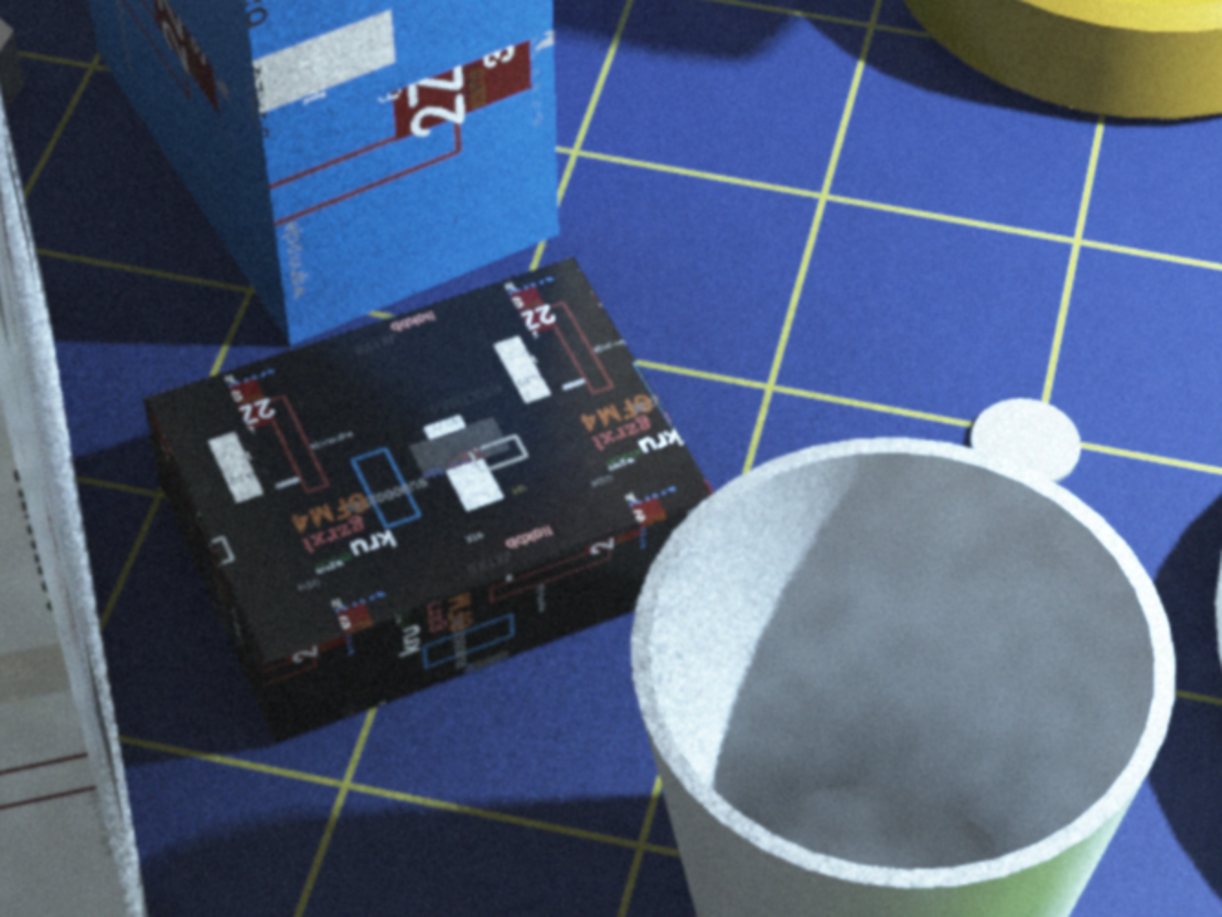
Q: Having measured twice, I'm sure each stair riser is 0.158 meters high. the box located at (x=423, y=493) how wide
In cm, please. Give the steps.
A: Distance ~ 58.0 cm
Edges: (201, 574), (660, 403)
Apparent size = sqrt((660 - 201)**2 + (574 - 403)**2) = 490 px
Focal length ~ 2990 px
Actual size = distance * apparent size / focal length = 58.0 * 490 / 2990 = 9.5 cm
